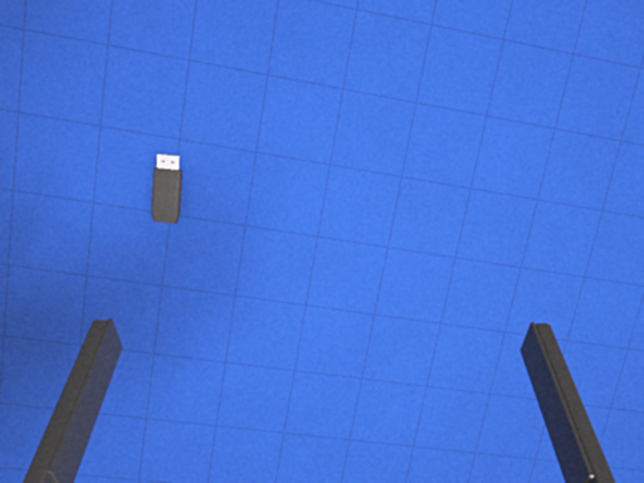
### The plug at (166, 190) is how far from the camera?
361 mm

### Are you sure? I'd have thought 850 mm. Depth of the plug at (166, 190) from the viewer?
361 mm

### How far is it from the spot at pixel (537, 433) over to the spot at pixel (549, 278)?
129 mm

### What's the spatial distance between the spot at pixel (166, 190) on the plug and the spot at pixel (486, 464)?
329 mm

